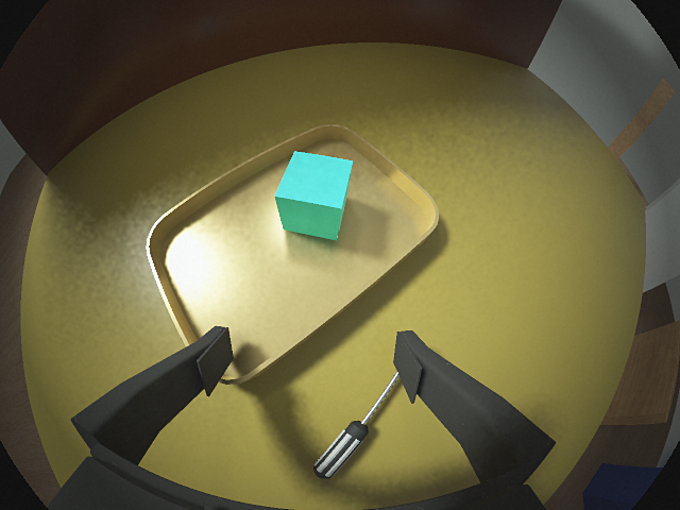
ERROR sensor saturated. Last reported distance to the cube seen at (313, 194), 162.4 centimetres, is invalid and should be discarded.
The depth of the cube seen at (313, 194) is 14.5 centimetres.
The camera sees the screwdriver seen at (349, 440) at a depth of 11.7 centimetres.
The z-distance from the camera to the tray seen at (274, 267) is 16.9 centimetres.
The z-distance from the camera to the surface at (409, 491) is 11 centimetres.
